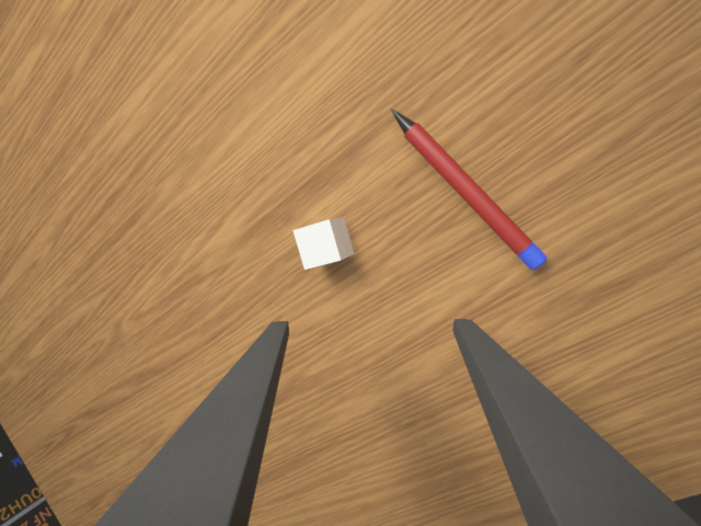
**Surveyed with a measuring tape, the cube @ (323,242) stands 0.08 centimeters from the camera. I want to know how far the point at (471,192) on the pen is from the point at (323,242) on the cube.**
8.3 centimeters.

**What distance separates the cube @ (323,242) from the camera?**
It looks closer to 21.7 centimeters, so I'd double-check that 0.08 centimeters.

